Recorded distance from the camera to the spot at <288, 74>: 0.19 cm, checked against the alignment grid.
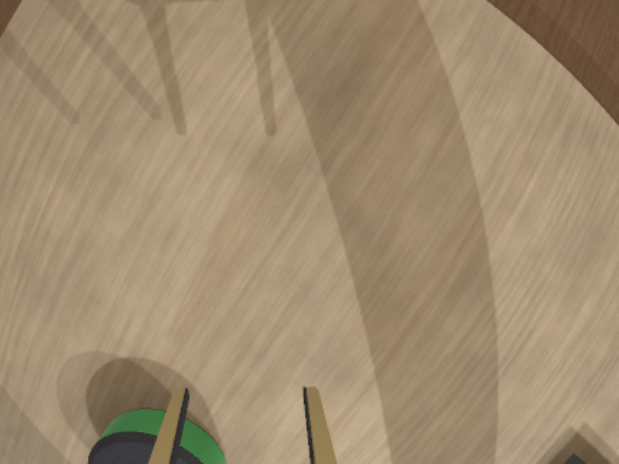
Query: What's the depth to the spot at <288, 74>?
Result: About 0.191m, going by the photo. Is 0.19 cm a typo?
